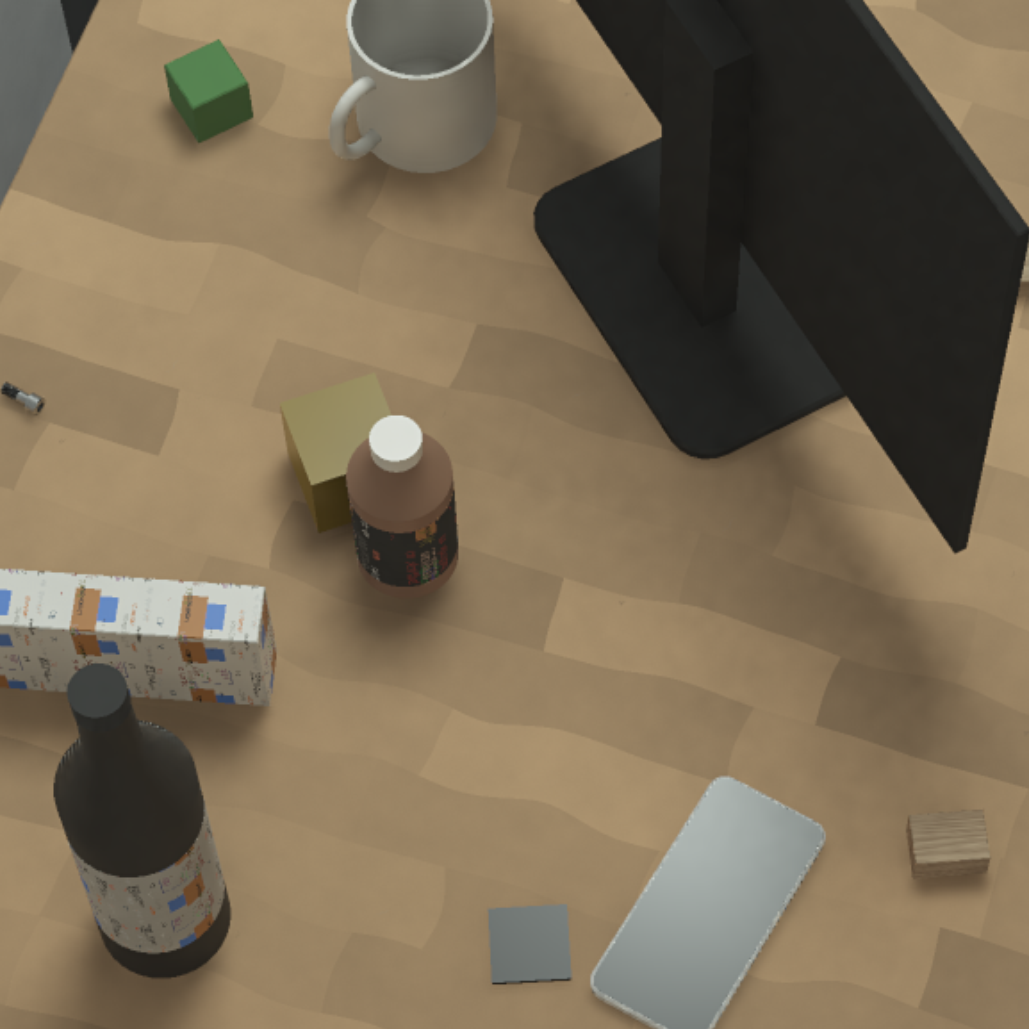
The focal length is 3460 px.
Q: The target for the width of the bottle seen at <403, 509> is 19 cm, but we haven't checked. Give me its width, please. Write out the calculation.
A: Distance ≈ 200.2 cm
Edges: (352, 512), (453, 501)
Span in pixels = sqrt((453 - 352)^2 + (512 - 501)^2) = 102 px
Real span = distance * span in pixels / focal length = 200.2 * 102 / 3460 = 5.9 cm
